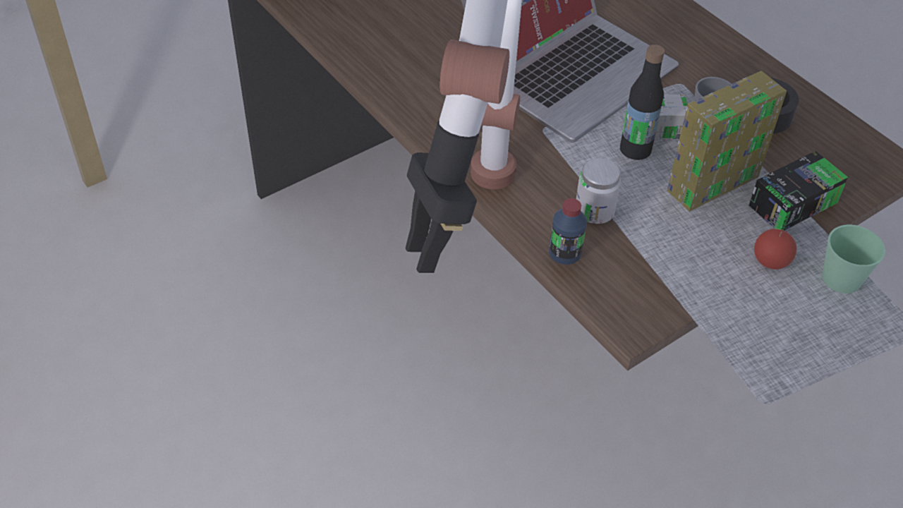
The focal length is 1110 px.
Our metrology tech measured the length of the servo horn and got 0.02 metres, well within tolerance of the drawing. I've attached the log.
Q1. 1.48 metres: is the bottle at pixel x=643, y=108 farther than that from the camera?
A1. Yes

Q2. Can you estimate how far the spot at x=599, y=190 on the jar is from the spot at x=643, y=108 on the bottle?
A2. 0.19 metres

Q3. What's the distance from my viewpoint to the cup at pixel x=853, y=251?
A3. 1.87 metres

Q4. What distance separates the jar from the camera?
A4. 1.88 metres

